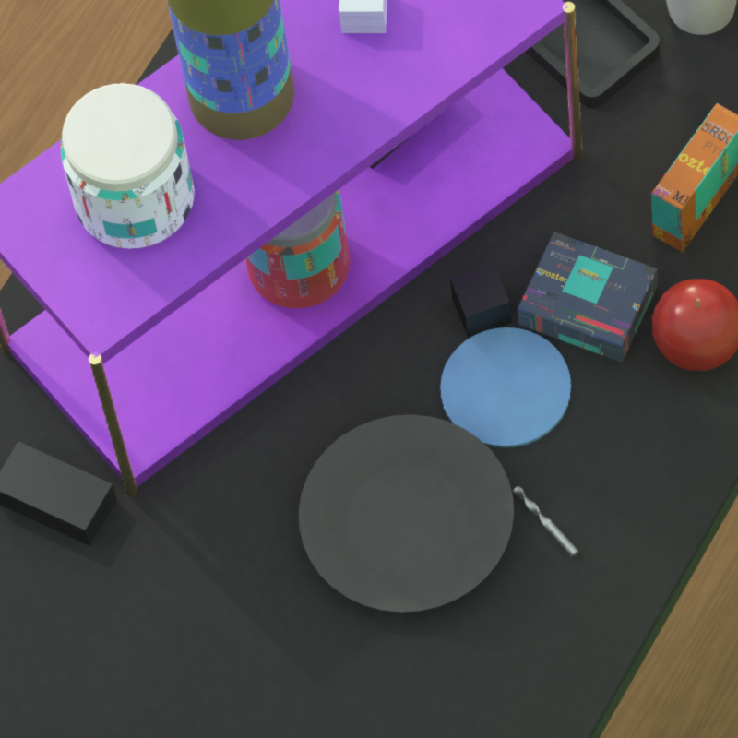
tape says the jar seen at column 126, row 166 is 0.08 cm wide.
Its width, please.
I think there's been a mix-up: it looks like 0.08 m, not 0.08 cm.
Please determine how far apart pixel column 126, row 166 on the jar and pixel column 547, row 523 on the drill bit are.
0.44 m
